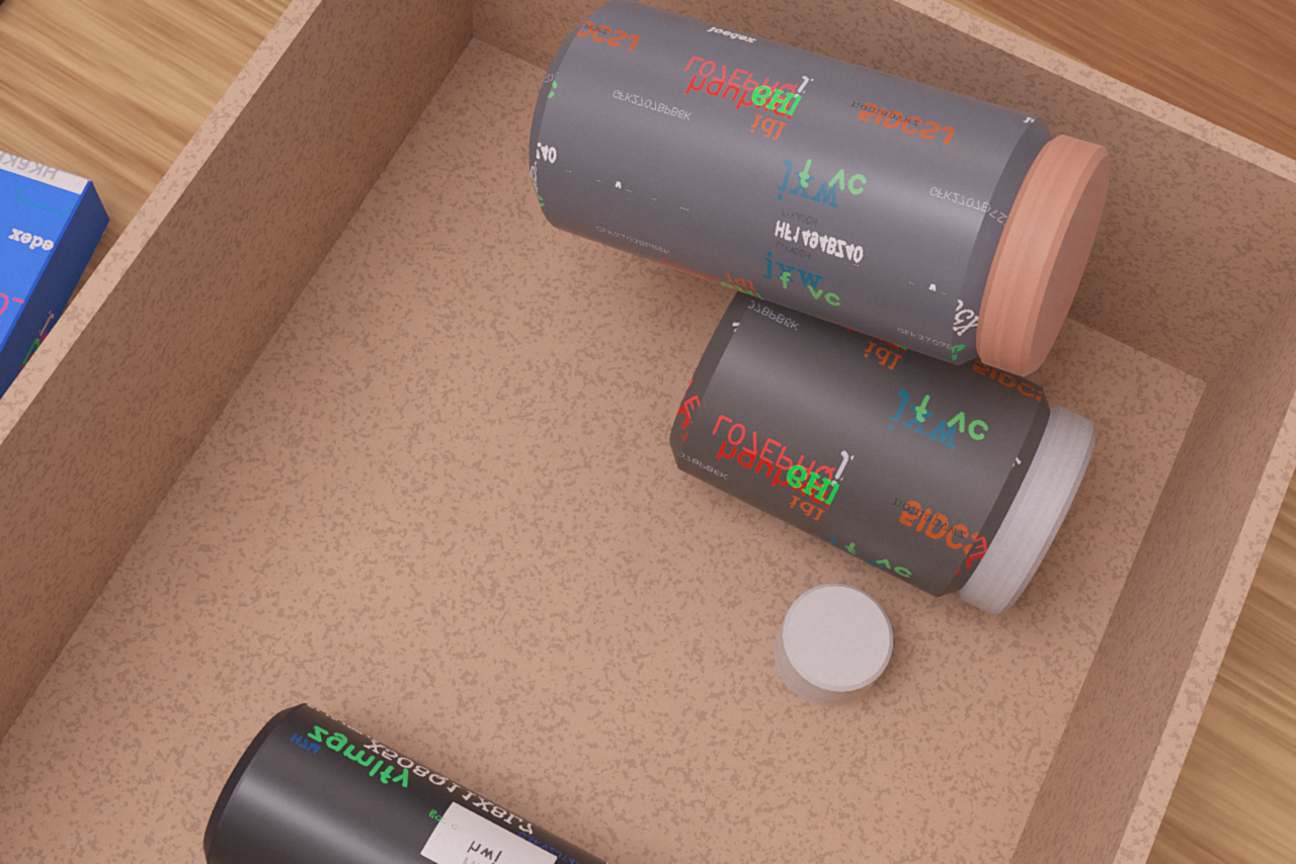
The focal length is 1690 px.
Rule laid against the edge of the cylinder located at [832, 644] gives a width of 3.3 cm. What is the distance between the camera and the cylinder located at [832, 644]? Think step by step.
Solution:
True size ~ 3.3 cm (as stated)
Endpoints: (787, 614), (879, 675)
Size in the image = sqrt((879 - 787)**2 + (675 - 614)**2) = 110 px
Distance from the camera = focal length * true size / size in the image = 1690 * 3.3 / 110 = 50.7 cm
